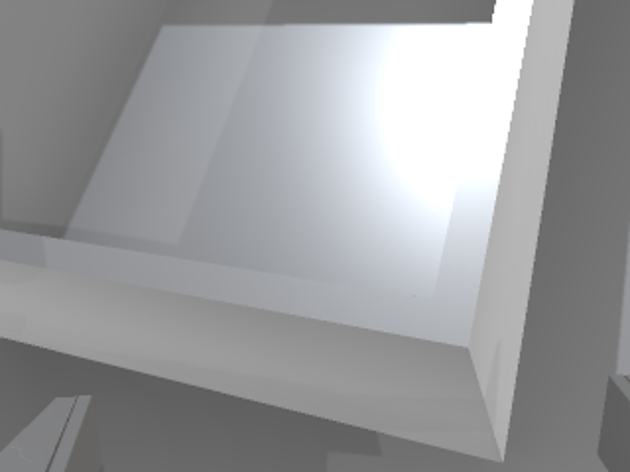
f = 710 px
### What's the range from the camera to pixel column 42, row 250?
12.4 cm

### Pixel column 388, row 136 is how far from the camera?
20.4 cm

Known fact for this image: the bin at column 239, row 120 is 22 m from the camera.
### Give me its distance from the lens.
22 m can't be right. It looks like about 22.3 cm.

